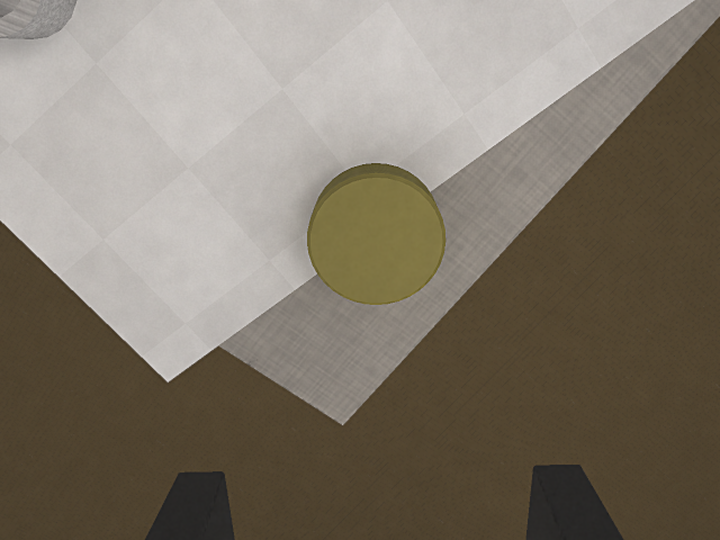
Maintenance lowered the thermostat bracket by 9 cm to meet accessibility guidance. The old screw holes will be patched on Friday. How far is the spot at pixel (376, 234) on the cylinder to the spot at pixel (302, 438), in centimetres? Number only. 115.9
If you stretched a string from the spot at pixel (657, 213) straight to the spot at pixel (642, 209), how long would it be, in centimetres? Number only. 3
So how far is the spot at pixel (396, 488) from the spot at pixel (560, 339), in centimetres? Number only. 53.2
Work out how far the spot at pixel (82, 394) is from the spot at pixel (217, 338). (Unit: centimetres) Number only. 117.1
